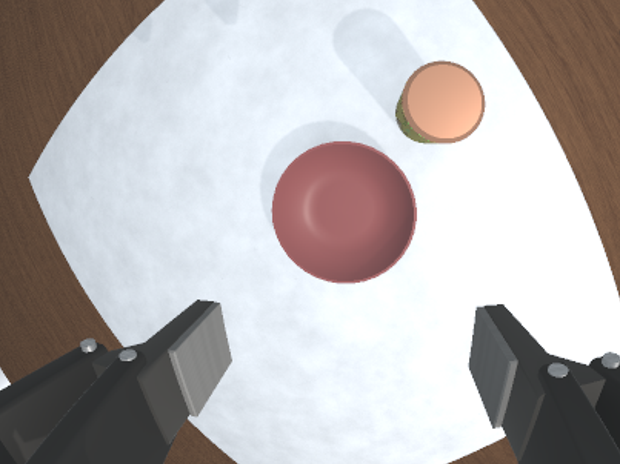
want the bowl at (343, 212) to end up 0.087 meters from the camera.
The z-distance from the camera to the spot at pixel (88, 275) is 0.506 meters.
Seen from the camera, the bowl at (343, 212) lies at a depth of 0.382 meters.
